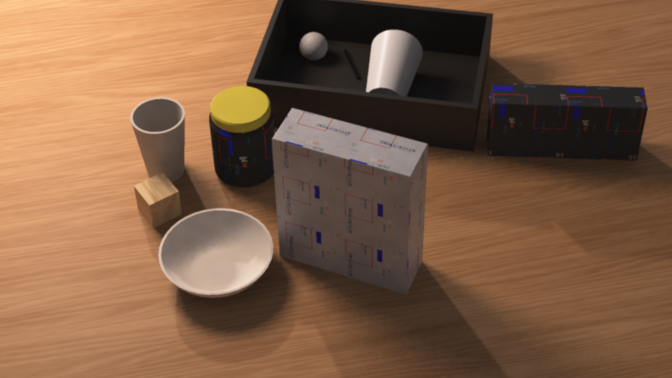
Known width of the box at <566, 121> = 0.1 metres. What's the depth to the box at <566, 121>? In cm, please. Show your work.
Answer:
Actual size ~ 10.0 cm, as given
Endpoints: (565, 157), (568, 85)
Size in the image = sqrt((568 - 565)**2 + (157 - 85)**2) = 72 px
Focal length ~ 1220 px
Distance = focal length * actual size / size in the image = 1220 * 10.0 / 72 = 169.4 cm
